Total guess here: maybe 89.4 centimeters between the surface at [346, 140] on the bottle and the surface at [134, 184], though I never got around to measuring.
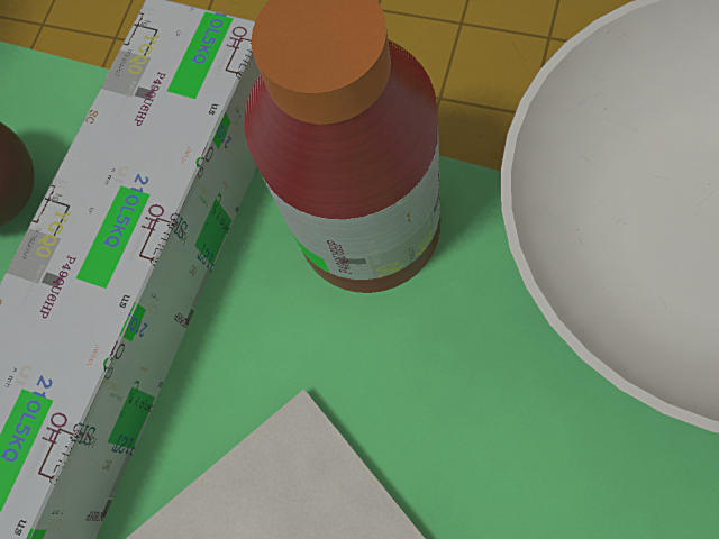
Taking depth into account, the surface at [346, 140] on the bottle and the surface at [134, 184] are 8.9 centimeters apart.
